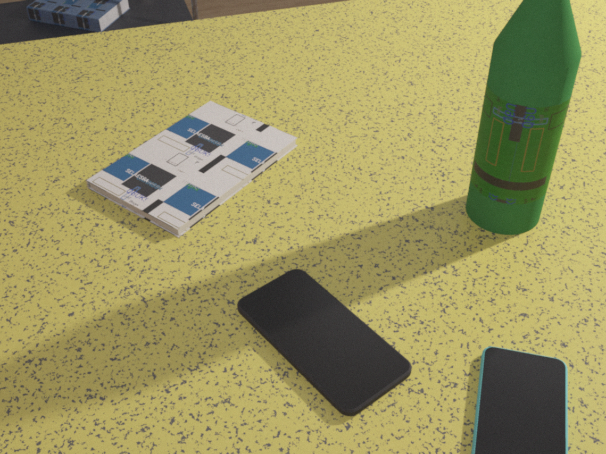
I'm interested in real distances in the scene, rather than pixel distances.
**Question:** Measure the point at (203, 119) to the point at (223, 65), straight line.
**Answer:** 0.15 m

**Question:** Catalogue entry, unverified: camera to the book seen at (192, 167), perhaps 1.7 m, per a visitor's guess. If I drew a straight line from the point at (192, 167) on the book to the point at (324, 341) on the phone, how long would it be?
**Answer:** 0.283 m

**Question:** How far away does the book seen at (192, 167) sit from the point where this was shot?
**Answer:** 0.83 m

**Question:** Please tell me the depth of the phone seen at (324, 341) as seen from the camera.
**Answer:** 0.647 m

